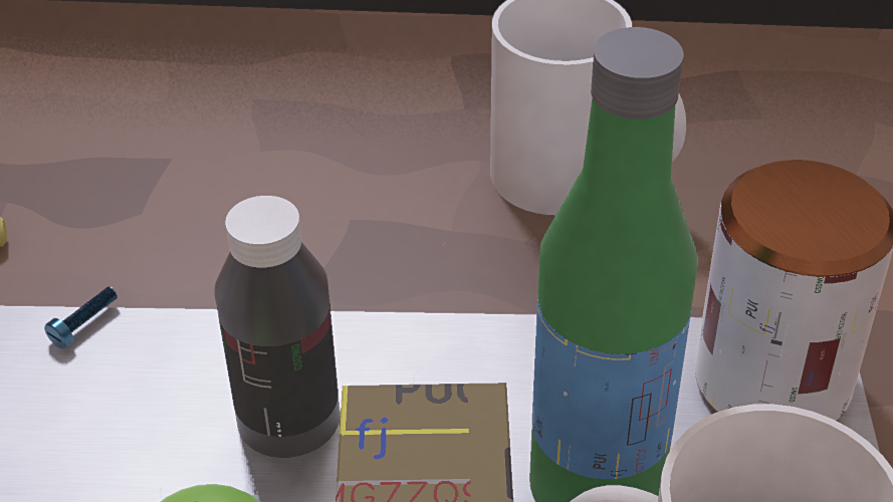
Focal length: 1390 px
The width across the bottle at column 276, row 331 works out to 0.05 m.
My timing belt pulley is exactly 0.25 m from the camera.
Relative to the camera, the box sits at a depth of 0.46 m.
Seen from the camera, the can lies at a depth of 0.57 m.
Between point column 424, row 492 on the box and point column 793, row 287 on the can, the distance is 0.2 m.
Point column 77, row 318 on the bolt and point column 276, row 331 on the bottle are 0.15 m apart.
